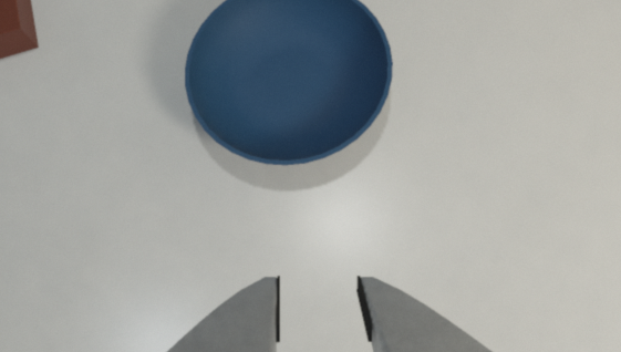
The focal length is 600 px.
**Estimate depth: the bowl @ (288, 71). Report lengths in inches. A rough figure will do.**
16 in.

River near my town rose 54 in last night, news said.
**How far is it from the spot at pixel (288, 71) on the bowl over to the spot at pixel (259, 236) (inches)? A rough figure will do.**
4 in.

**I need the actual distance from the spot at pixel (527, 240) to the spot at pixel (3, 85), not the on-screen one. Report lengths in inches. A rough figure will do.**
14 in.

